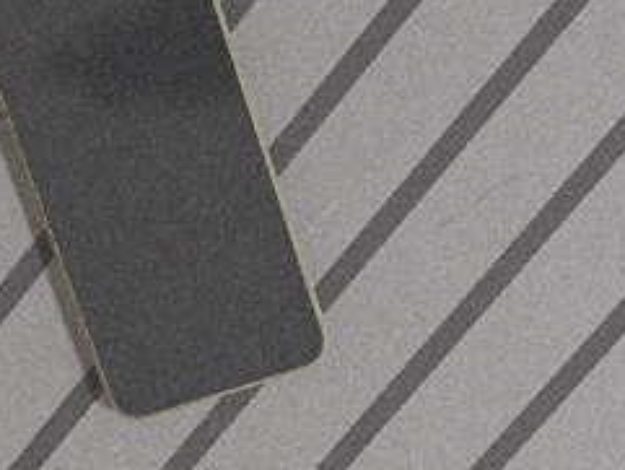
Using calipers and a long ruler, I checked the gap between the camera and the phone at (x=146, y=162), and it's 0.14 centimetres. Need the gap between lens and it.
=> About 35.3 centimetres, going by the photo. Is 0.14 centimetres a typo?
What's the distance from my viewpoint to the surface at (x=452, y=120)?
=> 37 centimetres
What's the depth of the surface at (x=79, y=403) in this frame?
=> 37.9 centimetres
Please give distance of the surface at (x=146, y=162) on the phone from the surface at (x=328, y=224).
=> 6.4 centimetres
